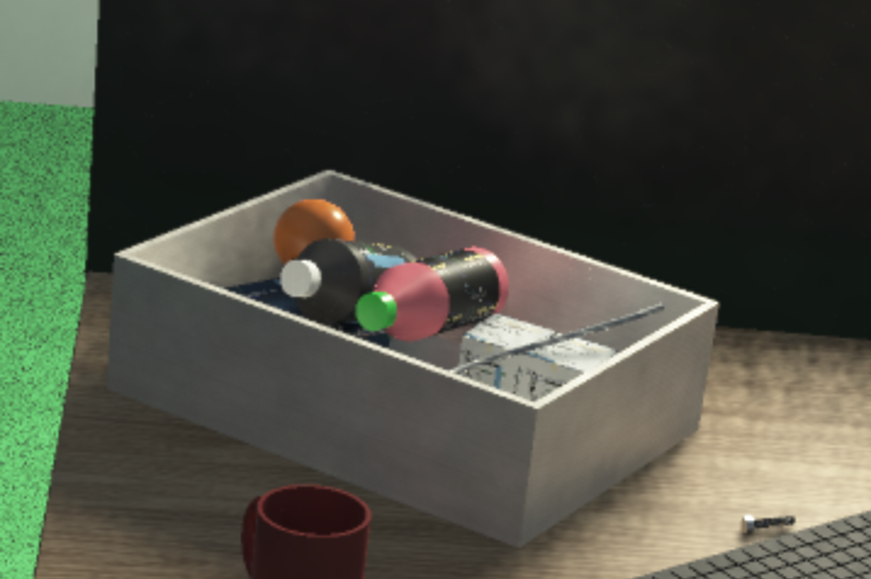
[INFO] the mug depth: 1.86m
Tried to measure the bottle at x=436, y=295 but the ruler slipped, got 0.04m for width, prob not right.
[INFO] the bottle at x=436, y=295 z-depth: 2.19m
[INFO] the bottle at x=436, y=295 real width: 0.06m
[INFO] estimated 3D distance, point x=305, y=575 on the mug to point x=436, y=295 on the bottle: 0.4m
